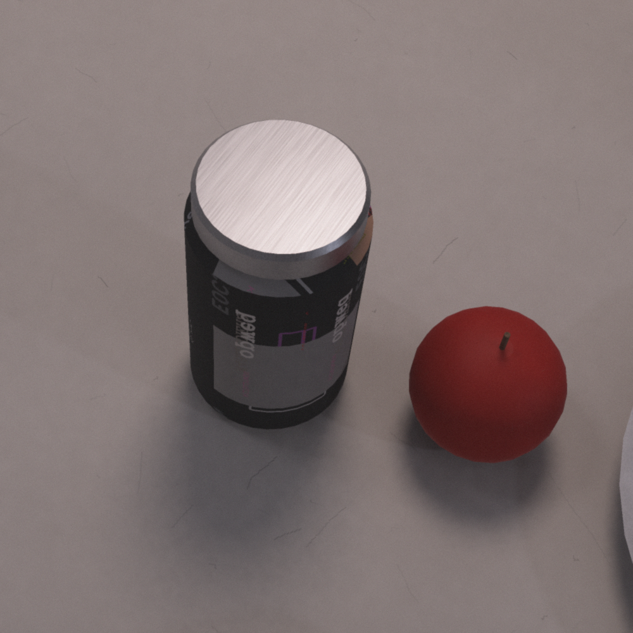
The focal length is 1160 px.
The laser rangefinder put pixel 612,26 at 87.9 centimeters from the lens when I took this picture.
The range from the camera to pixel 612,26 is 87.9 centimeters.
